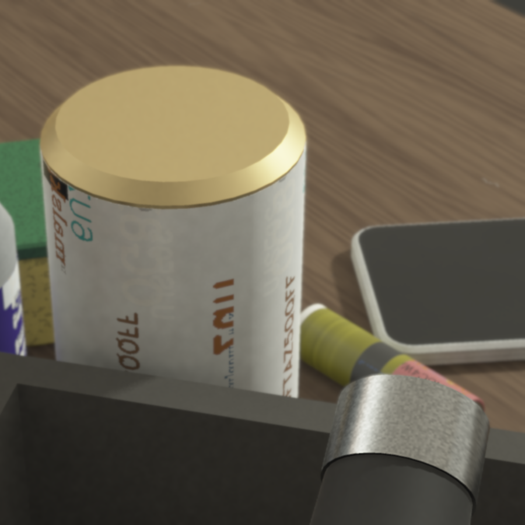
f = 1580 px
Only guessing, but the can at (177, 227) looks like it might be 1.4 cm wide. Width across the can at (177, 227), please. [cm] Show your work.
Distance from the camera: about 39.6 cm
Edge pixels: (46, 225), (302, 233)
Size in the image = sqrt((302 - 46)^2 + (233 - 225)^2) = 256 px
Actual size = distance from the camera * size in the image / focal length = 39.6 * 256 / 1580 = 6.4 cm
